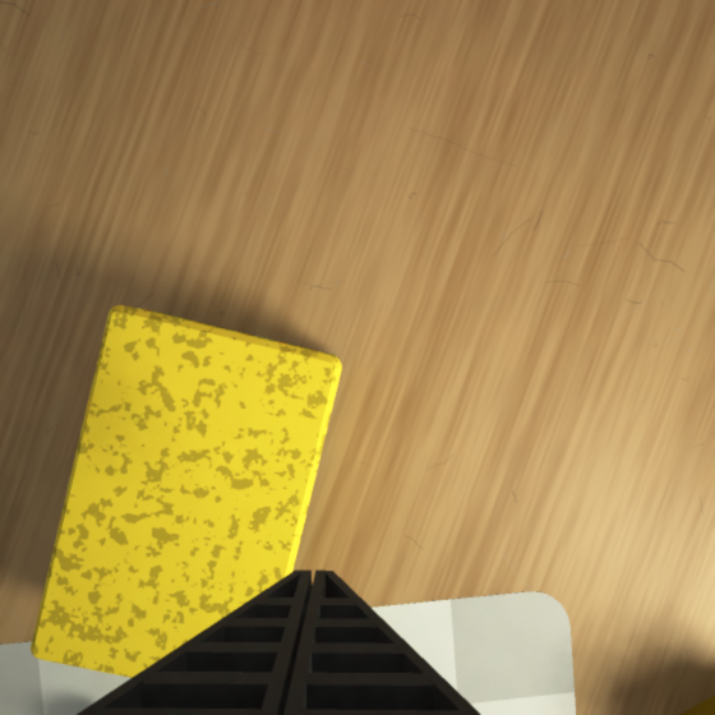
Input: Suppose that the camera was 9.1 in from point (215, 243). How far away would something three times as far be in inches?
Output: 27.3 in
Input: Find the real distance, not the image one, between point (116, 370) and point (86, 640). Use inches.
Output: 4.5 in
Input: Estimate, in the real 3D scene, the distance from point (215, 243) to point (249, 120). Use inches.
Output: 2.5 in
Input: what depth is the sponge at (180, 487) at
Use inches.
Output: 7.6 in
